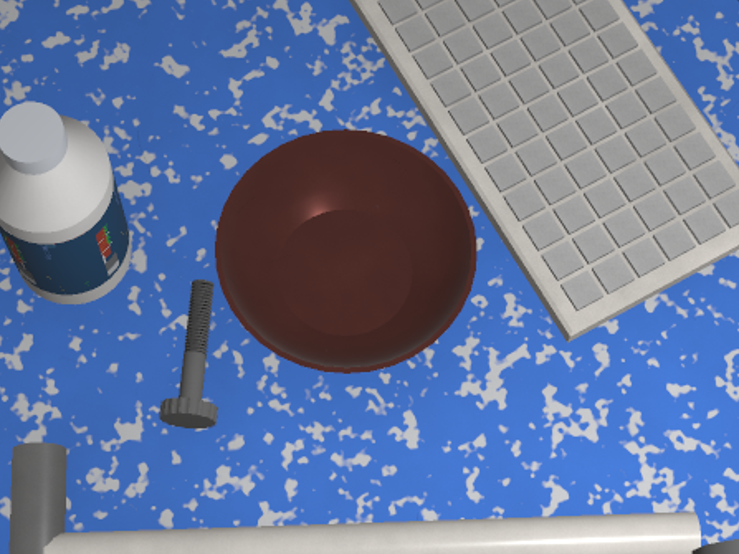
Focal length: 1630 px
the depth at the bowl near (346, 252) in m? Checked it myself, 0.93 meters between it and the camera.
0.93 meters.
